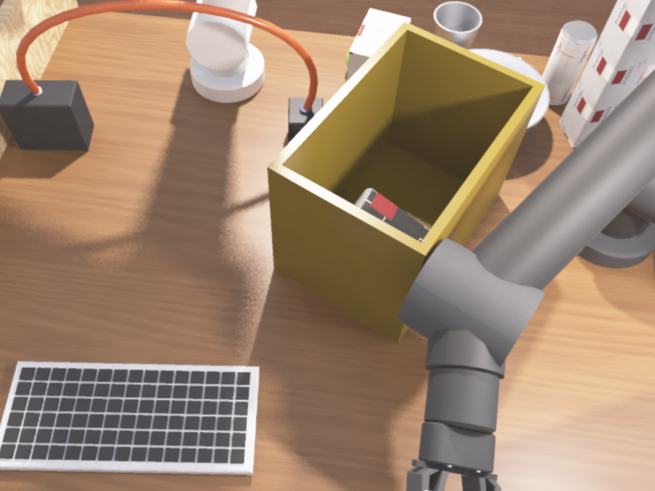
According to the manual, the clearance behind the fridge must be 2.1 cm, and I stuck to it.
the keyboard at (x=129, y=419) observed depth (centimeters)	77
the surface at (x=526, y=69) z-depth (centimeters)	106
